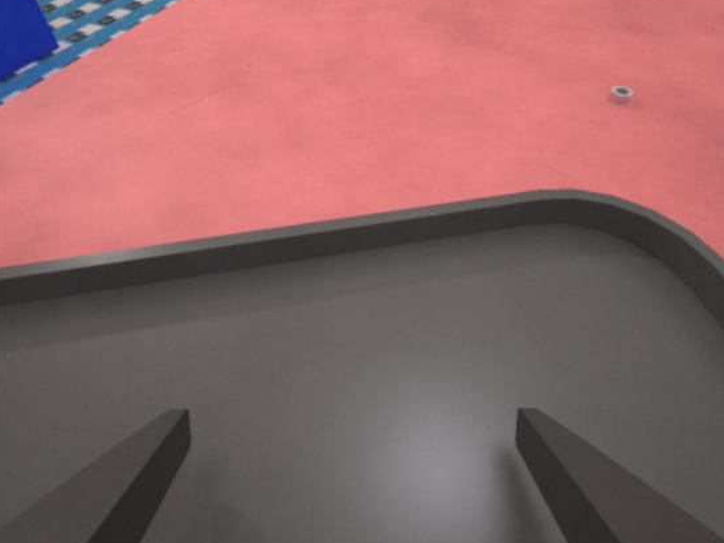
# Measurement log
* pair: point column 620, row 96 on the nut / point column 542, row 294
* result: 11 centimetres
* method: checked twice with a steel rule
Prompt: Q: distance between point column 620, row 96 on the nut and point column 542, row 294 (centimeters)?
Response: 11 cm.

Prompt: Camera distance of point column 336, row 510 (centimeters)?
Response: 8.8 cm.

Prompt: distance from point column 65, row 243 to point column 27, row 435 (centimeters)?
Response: 6 cm.

